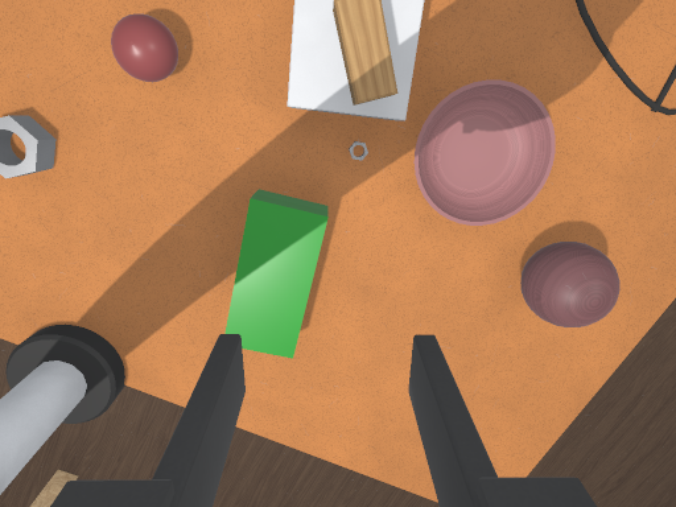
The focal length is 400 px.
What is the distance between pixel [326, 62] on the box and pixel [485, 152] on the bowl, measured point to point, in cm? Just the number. 13.9
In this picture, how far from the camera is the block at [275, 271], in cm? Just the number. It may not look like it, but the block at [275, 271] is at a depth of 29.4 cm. 29.4
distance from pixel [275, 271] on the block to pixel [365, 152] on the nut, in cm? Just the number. 11.1
